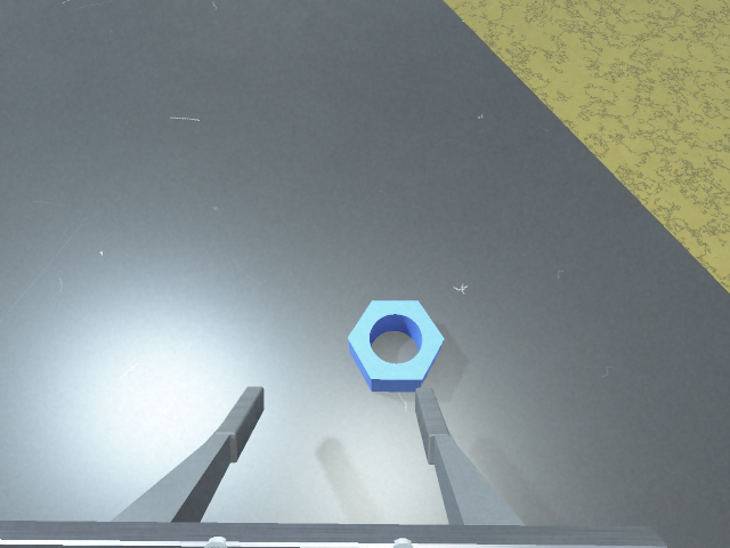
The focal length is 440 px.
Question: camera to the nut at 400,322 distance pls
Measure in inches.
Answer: It's roughly 8.4 in from the lens.

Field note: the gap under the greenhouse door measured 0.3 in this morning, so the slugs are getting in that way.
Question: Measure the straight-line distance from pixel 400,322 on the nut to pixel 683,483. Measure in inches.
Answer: It comes to 5.4 in.

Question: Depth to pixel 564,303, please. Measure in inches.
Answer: Approximately 9.1 in.

